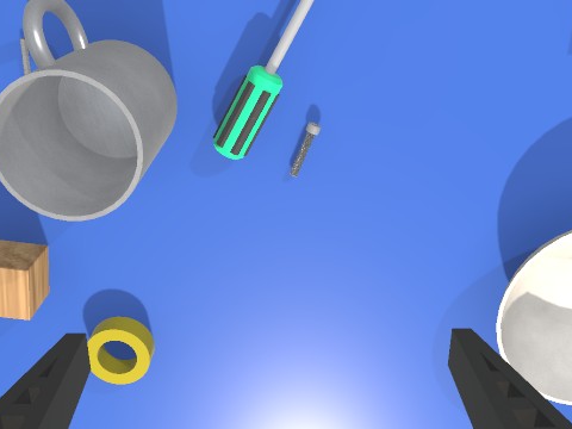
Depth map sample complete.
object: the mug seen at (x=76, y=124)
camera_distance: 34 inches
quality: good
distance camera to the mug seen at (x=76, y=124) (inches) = 34
